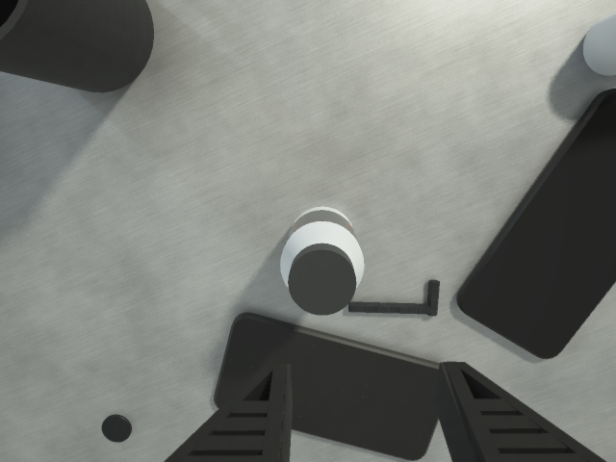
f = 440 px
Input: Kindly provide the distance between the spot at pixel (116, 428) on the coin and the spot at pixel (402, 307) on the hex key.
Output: 8.6 in
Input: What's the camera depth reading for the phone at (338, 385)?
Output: 11.5 in
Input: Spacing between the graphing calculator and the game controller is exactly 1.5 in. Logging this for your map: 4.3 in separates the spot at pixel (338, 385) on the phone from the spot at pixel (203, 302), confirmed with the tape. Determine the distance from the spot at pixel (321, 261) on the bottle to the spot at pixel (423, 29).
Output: 6.5 in
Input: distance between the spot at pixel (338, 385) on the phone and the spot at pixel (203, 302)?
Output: 4.3 in
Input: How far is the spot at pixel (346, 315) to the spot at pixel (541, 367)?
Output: 5.5 in
